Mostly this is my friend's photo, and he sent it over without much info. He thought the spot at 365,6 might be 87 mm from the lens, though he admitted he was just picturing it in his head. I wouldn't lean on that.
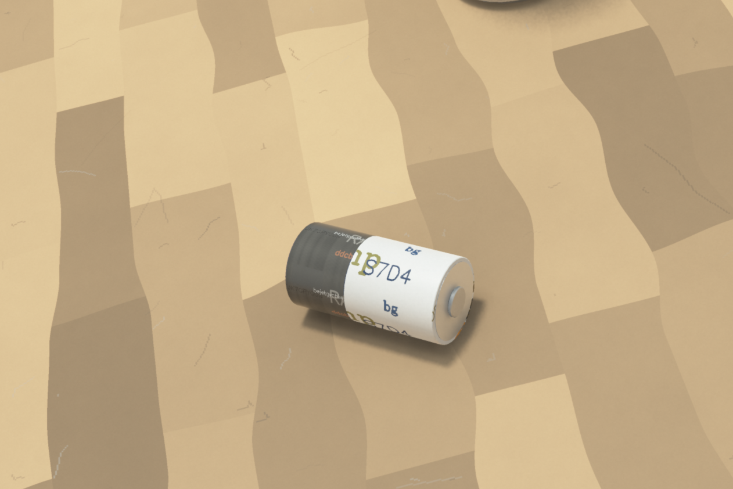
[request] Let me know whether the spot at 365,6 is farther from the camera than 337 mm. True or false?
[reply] True
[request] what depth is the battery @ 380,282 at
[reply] 421 mm
